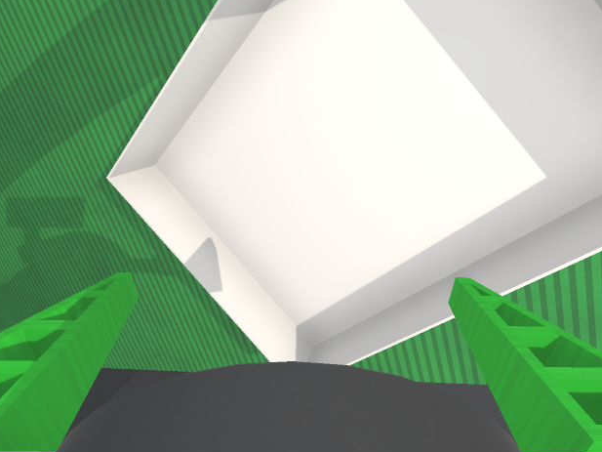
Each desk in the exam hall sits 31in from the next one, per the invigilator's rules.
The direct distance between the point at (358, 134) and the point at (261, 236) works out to 5.1in.
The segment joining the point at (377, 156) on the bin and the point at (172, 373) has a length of 60.1in.
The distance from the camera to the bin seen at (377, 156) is 9.9in.
